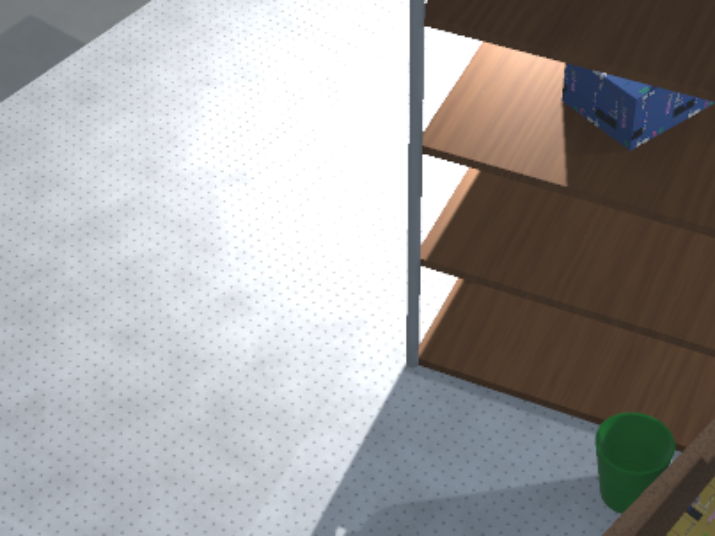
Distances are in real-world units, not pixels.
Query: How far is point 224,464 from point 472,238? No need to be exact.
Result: ~0.3 m
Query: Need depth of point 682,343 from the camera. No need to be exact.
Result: ~1.5 m
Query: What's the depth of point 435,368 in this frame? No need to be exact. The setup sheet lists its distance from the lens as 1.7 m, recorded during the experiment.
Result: 1.7 m
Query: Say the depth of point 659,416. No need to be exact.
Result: ~1.6 m
